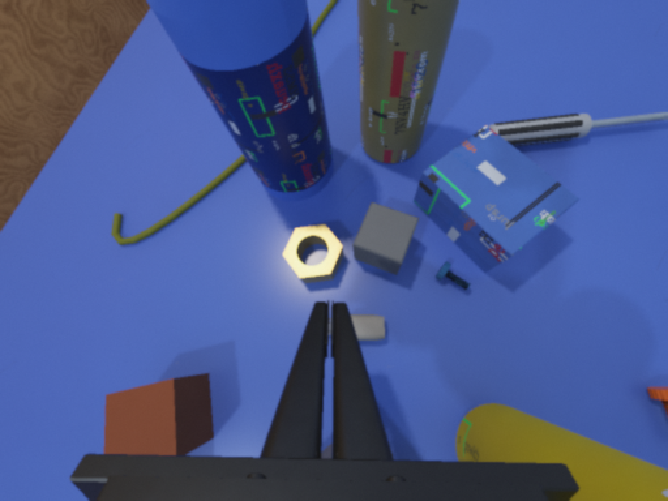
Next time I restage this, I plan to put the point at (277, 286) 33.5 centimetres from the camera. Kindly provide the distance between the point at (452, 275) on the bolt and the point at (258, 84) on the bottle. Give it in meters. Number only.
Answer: 0.171
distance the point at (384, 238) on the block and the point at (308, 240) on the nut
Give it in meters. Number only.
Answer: 0.062
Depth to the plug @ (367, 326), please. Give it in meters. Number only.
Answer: 0.202
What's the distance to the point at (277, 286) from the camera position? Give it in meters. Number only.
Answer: 0.231
